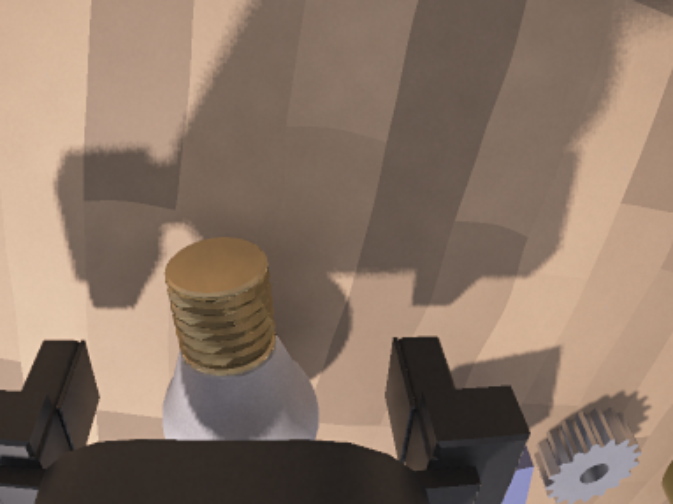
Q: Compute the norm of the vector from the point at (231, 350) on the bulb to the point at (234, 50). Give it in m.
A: ~0.072 meters
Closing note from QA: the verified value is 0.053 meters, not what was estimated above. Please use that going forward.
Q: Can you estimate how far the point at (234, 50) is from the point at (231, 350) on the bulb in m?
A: 0.053 meters
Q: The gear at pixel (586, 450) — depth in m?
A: ~0.156 meters
